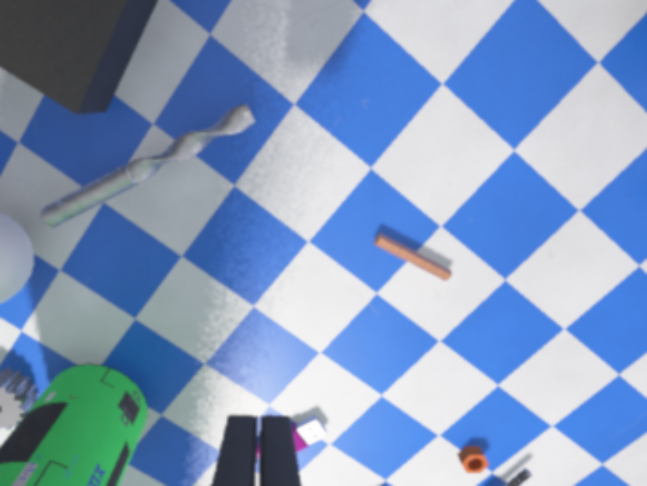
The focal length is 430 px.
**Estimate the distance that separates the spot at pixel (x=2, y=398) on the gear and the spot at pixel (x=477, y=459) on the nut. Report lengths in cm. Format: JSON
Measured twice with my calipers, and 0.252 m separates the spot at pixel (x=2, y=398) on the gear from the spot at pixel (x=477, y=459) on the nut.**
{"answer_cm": 25.2}

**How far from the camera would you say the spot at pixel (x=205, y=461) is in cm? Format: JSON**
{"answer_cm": 23.4}

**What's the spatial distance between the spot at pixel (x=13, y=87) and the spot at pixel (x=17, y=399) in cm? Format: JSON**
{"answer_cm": 14.7}

